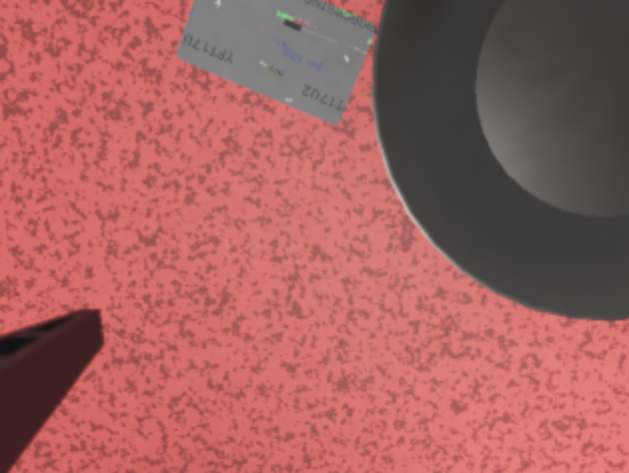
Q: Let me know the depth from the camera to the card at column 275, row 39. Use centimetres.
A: about 38 cm
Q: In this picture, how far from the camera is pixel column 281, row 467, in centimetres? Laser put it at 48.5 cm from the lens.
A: 48.5 cm
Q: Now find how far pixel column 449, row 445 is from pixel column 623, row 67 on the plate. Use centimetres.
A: about 24.3 cm
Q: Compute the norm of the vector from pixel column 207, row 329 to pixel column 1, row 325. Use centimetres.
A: about 12.1 cm
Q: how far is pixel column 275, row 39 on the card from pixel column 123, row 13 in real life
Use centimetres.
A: about 7.9 cm
